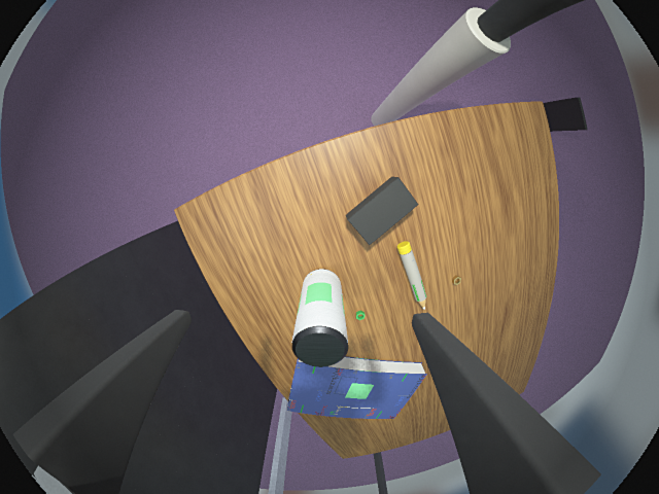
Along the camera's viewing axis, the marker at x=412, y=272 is 30 centimetres out.
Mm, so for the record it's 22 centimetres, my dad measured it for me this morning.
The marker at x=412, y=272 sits 22 centimetres from the camera.
